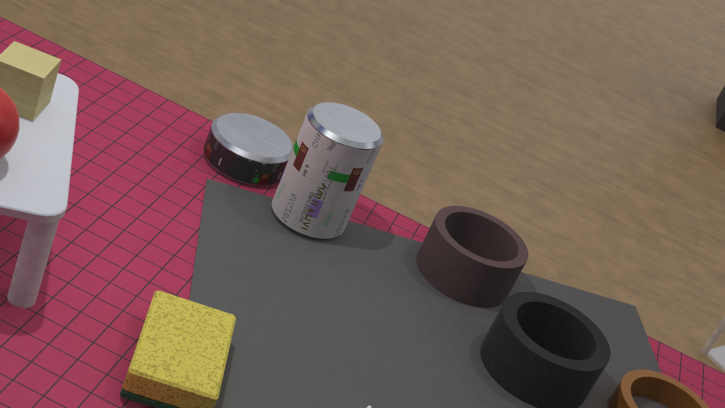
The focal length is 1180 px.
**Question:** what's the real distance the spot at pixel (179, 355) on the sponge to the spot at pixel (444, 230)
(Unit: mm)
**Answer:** 335

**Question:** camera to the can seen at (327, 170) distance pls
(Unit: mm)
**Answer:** 1058

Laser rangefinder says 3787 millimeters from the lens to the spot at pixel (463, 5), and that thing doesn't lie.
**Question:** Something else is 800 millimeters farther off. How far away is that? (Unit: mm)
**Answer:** 4587

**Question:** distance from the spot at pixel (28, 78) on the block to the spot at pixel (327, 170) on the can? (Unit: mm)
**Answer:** 280

